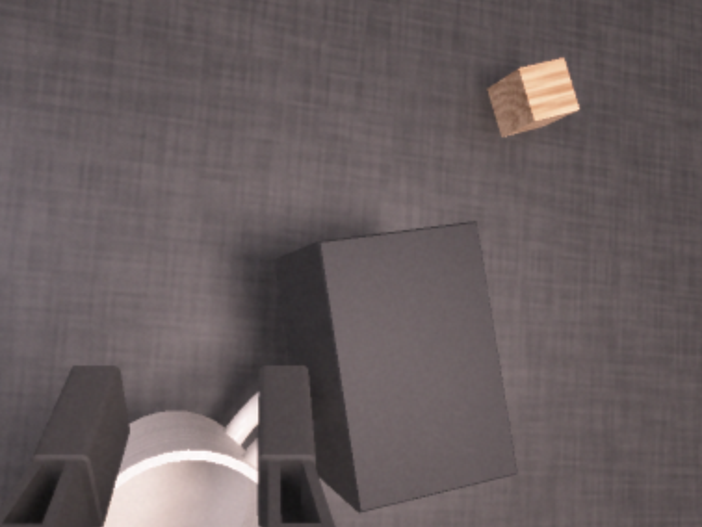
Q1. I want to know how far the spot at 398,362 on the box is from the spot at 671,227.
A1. Around 9.3 in.

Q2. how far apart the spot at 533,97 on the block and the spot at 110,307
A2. Around 9.3 in.

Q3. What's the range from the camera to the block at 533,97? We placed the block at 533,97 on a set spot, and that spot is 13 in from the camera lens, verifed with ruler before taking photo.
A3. 13 in.

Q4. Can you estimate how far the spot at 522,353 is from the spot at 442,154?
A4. Around 4.8 in.

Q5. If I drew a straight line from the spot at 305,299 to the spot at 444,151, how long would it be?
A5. Around 5.4 in.

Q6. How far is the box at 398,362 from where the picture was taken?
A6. Around 9.3 in.

